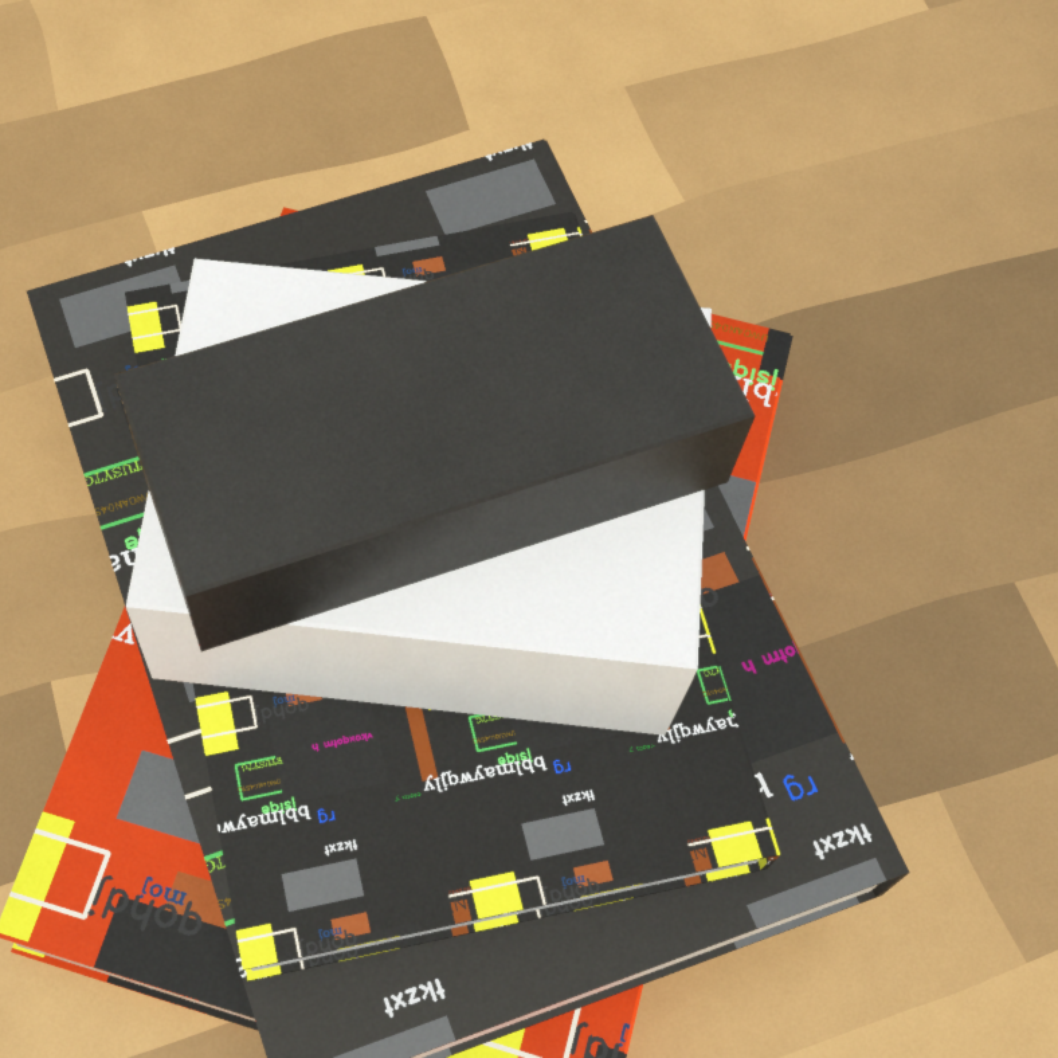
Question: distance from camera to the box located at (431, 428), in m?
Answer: about 0.358 m

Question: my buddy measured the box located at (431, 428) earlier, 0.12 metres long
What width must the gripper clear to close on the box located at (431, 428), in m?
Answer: about 0.059 m

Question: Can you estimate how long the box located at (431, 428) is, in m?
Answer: 0.12 m

